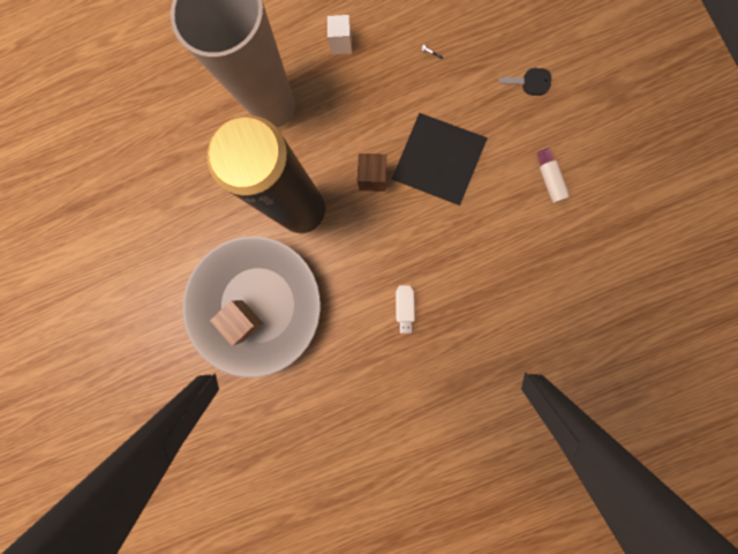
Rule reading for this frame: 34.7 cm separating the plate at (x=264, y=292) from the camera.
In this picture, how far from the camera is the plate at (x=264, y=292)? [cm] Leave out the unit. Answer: 34.7
